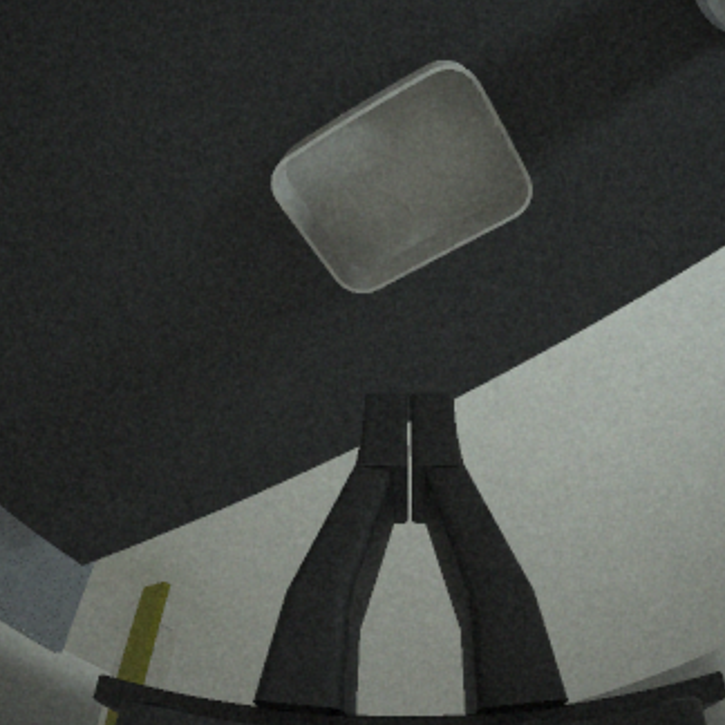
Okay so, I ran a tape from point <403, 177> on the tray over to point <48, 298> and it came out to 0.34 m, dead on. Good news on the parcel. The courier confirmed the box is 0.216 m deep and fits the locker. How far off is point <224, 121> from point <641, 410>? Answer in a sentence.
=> I get 1.34 m.
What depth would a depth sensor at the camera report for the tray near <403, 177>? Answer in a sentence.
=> The camera is 0.339 m from the tray near <403, 177>.
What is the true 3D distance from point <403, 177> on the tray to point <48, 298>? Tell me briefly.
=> 0.34 m
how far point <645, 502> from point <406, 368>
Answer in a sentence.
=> I get 1.528 m.
